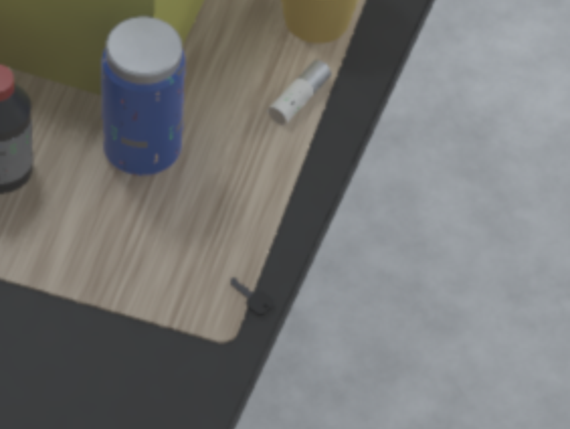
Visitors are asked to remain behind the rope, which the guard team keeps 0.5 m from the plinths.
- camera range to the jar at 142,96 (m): 2.37
